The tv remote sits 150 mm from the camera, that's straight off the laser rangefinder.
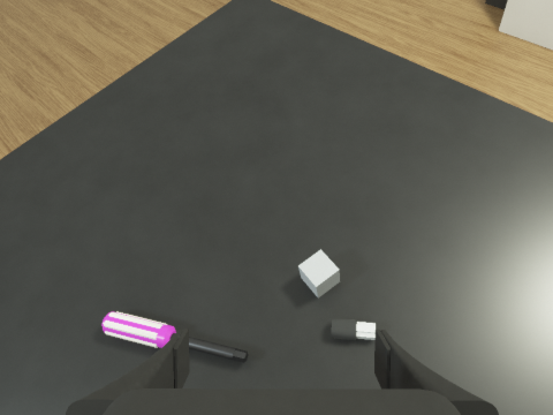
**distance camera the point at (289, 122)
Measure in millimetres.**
496 mm

